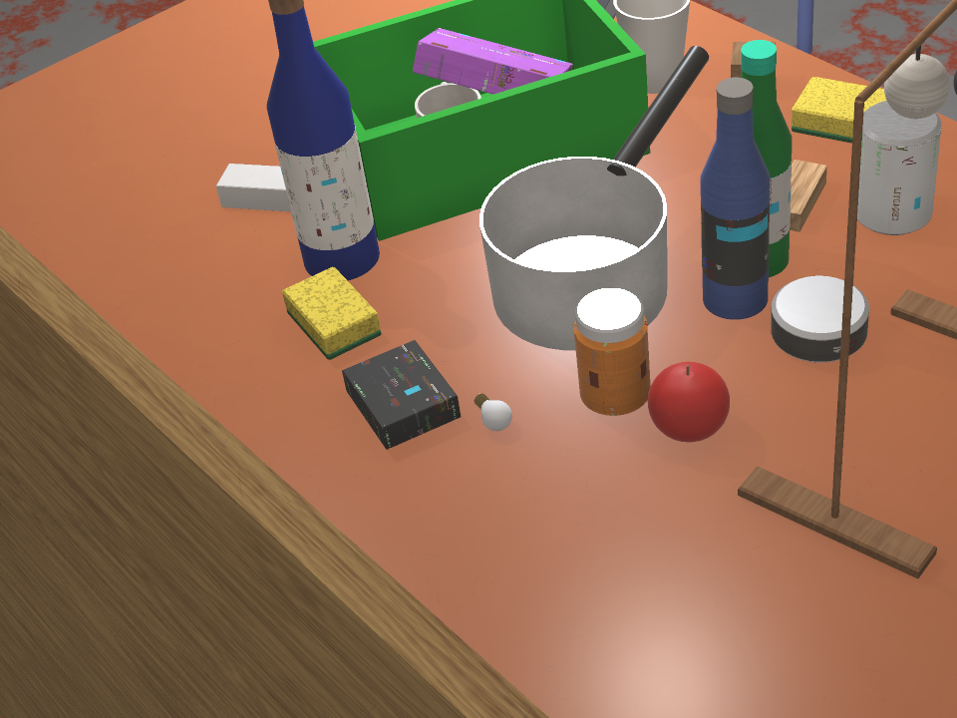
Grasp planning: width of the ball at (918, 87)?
42 mm.
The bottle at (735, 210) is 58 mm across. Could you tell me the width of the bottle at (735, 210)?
58 mm.
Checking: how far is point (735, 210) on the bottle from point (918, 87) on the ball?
341 mm.
